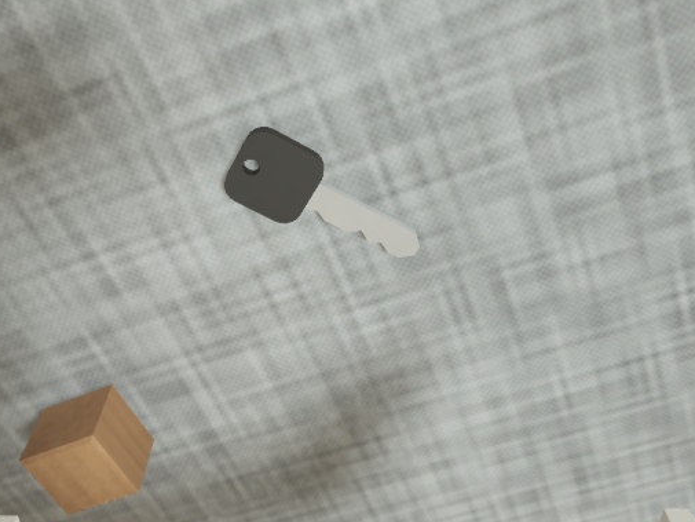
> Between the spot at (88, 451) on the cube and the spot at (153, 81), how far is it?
3.7 inches
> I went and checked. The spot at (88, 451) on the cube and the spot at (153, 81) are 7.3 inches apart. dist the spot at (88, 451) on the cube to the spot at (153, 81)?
7.3 inches
